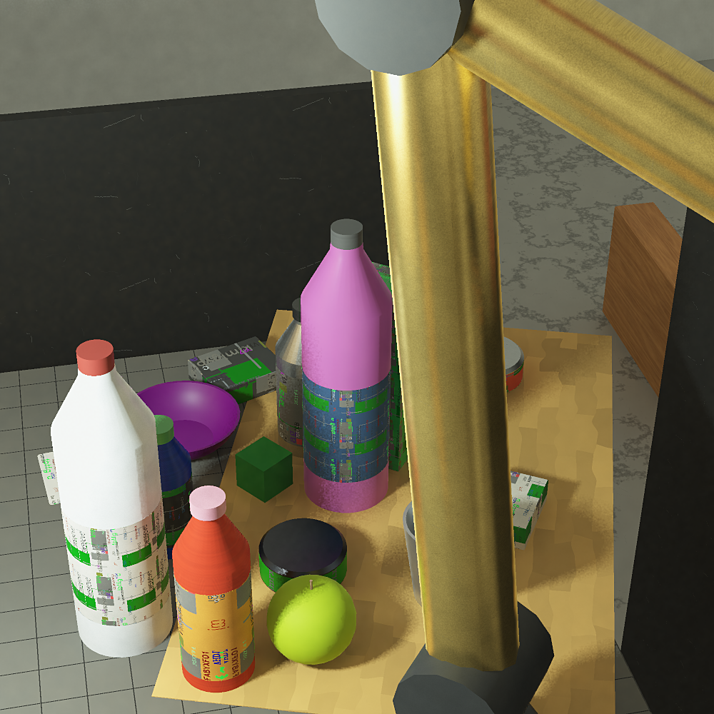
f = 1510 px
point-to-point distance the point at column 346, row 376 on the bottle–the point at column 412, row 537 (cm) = 17.3
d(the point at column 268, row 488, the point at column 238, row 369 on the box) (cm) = 20
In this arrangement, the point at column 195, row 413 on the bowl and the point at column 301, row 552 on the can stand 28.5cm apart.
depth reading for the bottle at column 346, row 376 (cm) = 144.3
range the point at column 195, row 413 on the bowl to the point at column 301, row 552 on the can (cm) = 28.5
